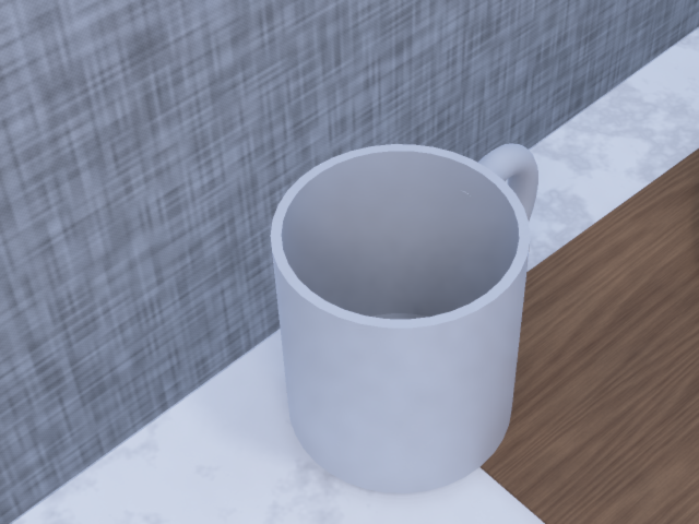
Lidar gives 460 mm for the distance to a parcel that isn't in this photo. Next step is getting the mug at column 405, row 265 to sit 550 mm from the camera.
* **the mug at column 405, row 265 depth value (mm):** 406
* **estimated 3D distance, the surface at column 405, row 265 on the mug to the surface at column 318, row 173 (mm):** 56
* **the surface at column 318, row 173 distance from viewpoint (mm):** 365
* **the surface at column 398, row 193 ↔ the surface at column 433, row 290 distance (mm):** 44
